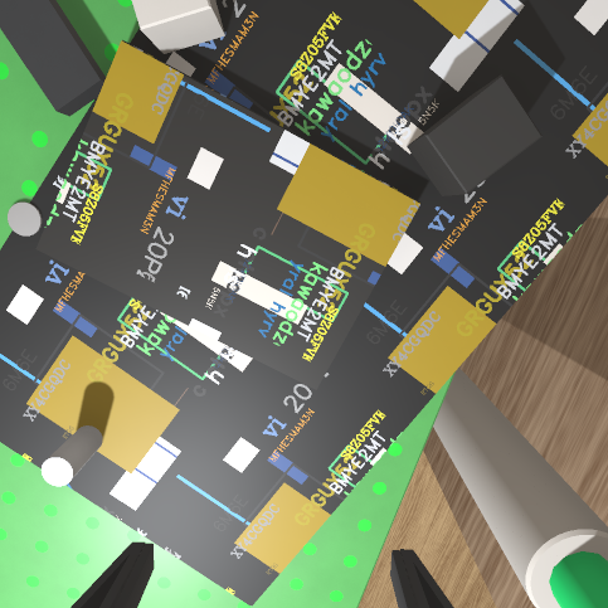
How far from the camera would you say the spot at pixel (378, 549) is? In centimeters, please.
Approximately 43.1 centimetres

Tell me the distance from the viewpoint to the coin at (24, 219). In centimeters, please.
Approximately 37.7 centimetres

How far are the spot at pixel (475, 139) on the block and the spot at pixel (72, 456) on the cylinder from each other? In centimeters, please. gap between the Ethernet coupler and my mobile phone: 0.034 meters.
Approximately 35.4 centimetres

